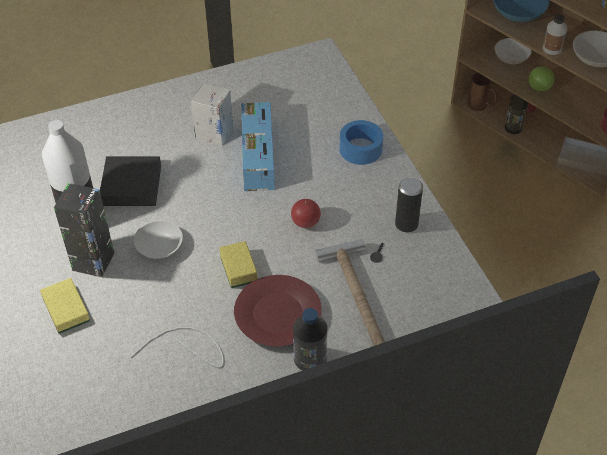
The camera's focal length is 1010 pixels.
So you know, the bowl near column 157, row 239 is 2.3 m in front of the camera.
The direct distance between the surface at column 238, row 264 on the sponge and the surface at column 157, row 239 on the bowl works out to 0.2 m.
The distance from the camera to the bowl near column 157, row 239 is 2.3 m.
